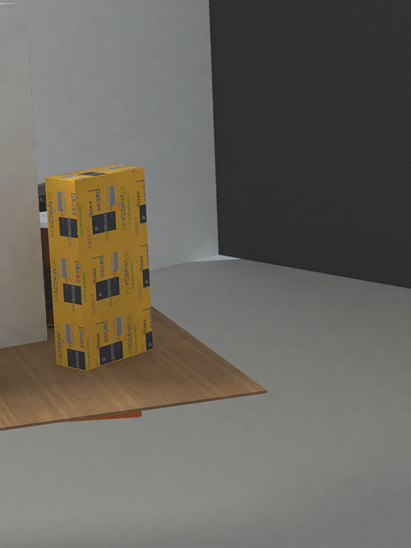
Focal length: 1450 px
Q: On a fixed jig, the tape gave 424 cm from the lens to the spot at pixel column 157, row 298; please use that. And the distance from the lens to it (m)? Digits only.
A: 4.24
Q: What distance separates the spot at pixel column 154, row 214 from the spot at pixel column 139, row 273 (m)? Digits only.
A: 3.56
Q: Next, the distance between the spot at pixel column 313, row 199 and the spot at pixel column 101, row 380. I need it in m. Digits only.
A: 3.49
